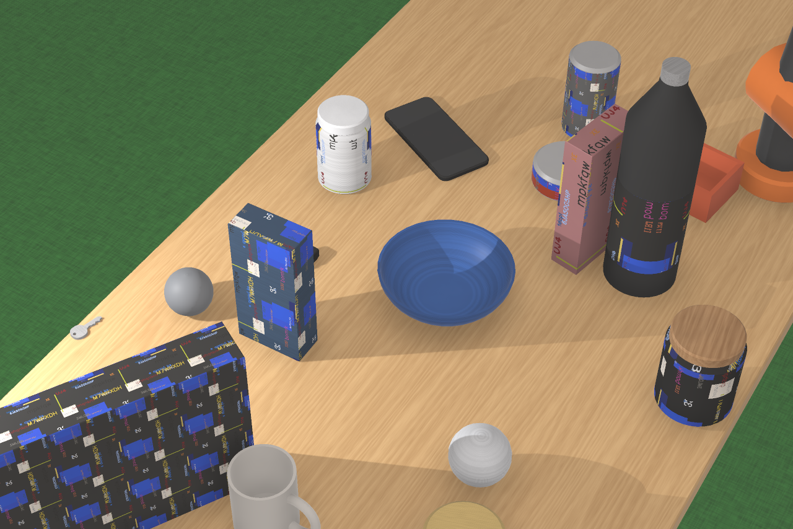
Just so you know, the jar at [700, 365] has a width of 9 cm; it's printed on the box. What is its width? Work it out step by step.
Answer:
Physical span = 9.0 cm (given)
So the width is 9.0 cm.
